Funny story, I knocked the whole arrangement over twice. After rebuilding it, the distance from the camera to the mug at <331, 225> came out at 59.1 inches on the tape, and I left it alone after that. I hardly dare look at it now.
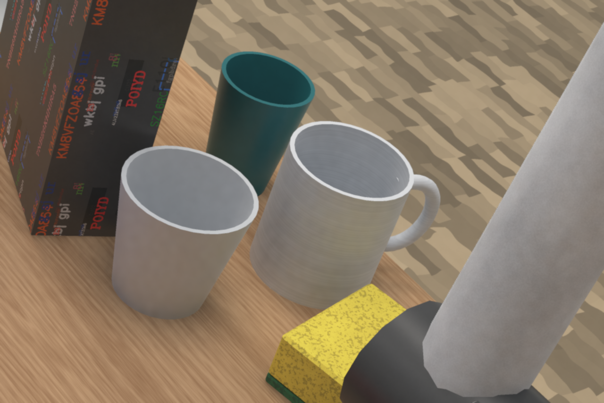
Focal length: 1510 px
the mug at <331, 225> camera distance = 59.1 inches
